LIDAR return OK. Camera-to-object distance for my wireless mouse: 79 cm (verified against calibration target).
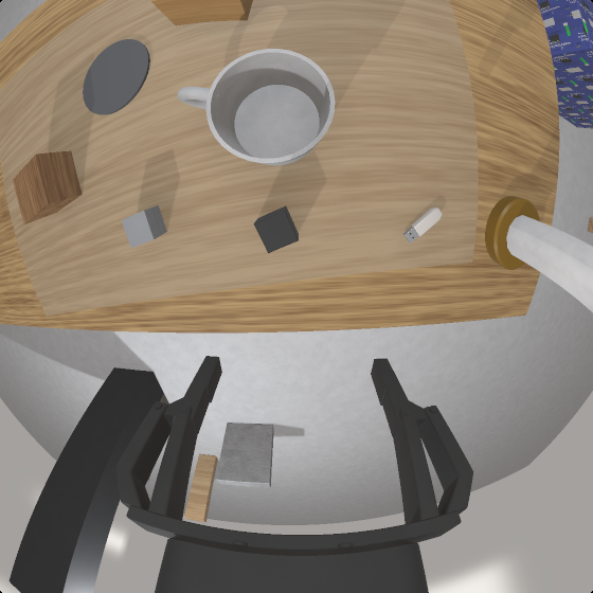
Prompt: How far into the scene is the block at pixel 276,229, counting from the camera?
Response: 21.4 cm.

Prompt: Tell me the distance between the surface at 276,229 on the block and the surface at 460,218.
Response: 19.7 cm.

